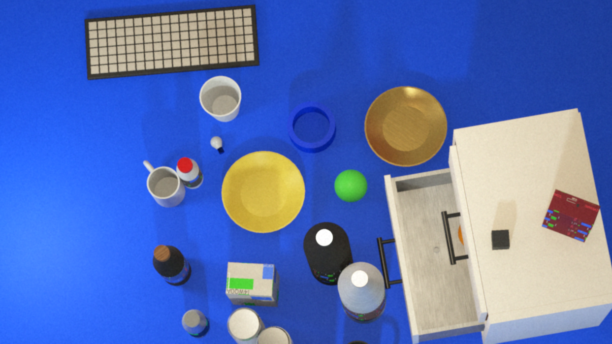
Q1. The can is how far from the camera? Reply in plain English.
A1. It's 3.57 m away.

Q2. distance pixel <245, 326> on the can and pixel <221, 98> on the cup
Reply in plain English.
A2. My estimate is 0.51 m.

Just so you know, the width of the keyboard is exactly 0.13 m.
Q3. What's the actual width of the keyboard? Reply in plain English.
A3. 0.13 m

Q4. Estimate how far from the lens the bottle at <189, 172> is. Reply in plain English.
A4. 3.63 m.

